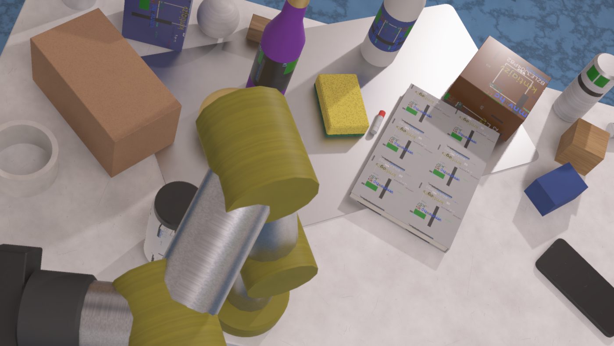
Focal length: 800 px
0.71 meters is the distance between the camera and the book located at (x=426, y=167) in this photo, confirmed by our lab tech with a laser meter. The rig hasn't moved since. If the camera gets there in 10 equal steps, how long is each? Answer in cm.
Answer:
7.1
